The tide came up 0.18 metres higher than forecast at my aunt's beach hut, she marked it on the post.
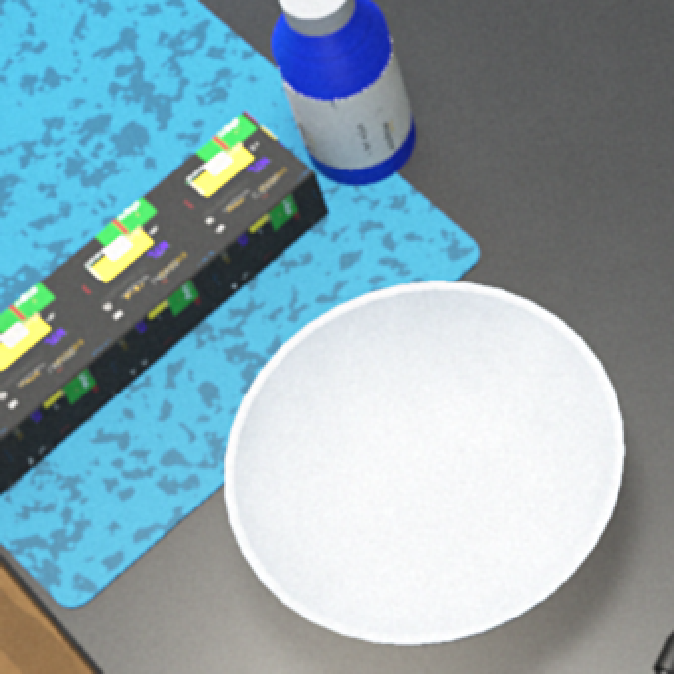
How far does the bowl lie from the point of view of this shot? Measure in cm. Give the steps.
Actual span ≈ 16.0 cm
Endpoints: (226, 463), (621, 463)
Span in pixels = 621 - 226 = 395 px
Focal length ≈ 2970 px
Distance = focal length * actual span / span in pixels = 2970 * 16.0 / 395 = 120.3 cm
